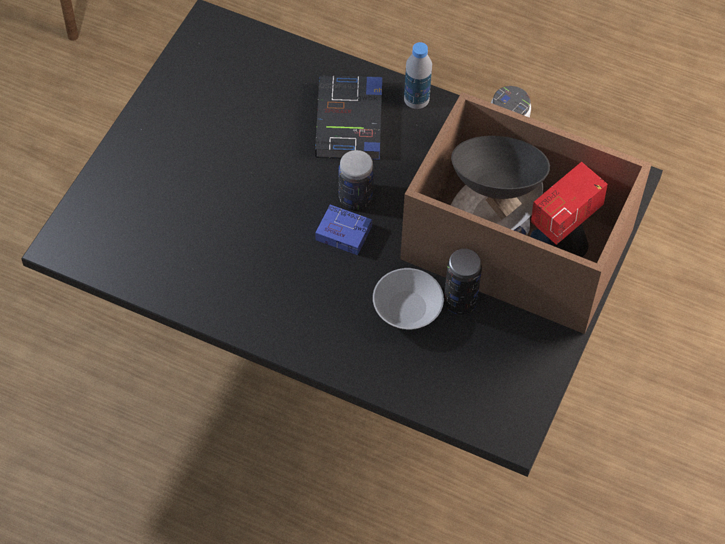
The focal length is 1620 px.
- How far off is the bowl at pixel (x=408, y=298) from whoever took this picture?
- 10 ft
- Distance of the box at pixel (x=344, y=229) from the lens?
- 10.2 ft
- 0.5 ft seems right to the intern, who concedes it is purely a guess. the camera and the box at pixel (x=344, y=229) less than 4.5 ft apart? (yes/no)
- no
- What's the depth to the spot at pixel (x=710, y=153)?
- 13.4 ft
